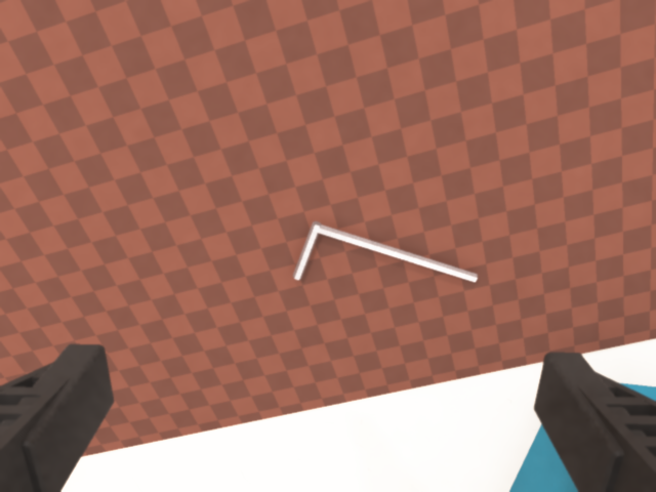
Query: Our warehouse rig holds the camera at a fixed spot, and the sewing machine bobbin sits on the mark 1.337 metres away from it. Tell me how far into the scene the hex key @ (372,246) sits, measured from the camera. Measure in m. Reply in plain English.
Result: Maybe 0.205 m.
